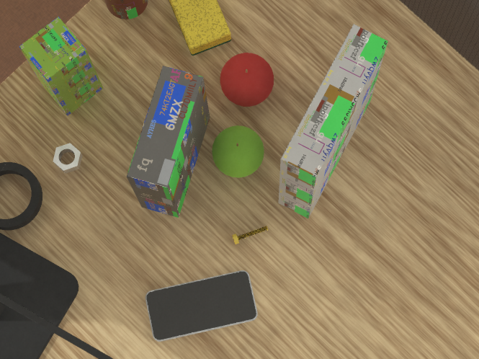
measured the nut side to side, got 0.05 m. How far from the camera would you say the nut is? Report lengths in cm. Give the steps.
True size = 5.0 cm (from the question)
Endpoints: (56, 148), (79, 168)
Size in the image = √((79 − 56)² + (168 − 148)²) = 30 px
Focal length ≈ 1210 px
Depth = focal length × true size / size in the image = 1210 × 5.0 / 30 = 201.7 cm
